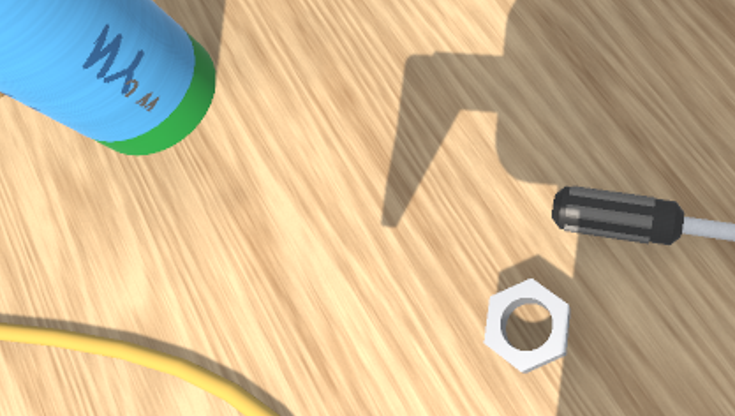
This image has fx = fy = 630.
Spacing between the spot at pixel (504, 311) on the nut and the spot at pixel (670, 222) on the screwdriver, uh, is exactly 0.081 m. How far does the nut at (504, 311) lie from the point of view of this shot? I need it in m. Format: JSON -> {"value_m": 0.269}
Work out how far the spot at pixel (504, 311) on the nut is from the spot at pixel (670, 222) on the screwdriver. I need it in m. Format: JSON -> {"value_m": 0.081}
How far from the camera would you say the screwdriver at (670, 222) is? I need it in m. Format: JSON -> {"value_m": 0.25}
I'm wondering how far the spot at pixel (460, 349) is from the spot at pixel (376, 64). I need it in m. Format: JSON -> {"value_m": 0.158}
